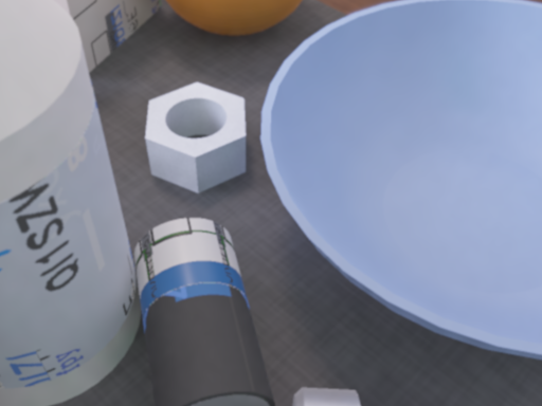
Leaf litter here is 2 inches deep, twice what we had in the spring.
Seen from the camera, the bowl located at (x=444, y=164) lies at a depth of 10 inches.
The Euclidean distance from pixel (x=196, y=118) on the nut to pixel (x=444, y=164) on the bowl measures 4 inches.
